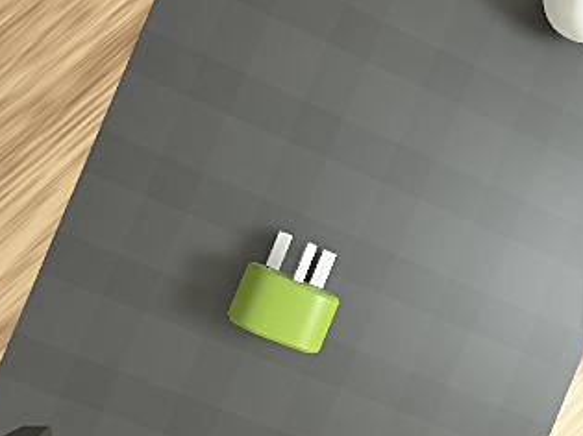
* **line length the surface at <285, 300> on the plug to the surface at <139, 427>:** 9.7 cm.
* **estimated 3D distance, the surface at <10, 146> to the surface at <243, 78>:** 10.8 cm.
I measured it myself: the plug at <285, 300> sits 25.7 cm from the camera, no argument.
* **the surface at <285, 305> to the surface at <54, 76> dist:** 14.7 cm.
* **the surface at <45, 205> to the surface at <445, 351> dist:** 20 cm.
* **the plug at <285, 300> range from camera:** 25.7 cm.
